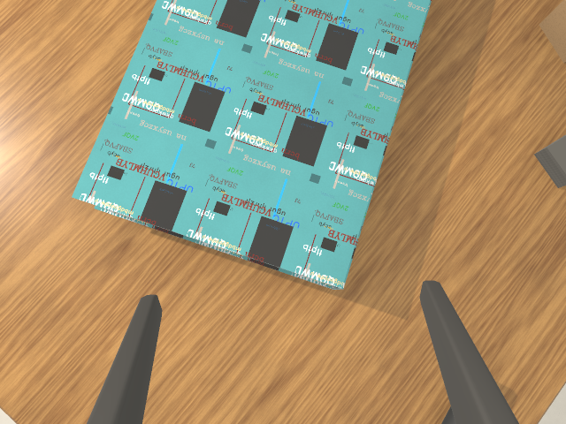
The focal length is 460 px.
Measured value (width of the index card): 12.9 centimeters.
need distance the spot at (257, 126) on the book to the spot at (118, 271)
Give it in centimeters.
12.1

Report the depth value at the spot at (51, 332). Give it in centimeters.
27.1

